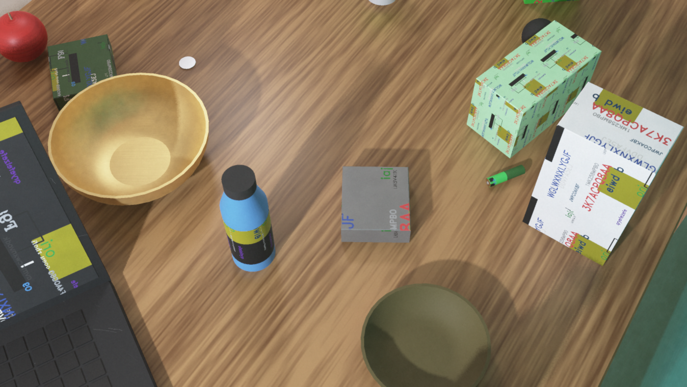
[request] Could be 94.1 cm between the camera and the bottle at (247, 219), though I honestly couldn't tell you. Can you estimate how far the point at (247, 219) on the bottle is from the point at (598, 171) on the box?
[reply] 31.9 cm
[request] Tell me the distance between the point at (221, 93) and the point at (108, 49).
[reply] 14.6 cm
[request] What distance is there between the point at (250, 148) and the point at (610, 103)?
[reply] 39 cm
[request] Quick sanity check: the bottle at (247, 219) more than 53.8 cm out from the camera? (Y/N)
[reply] Y
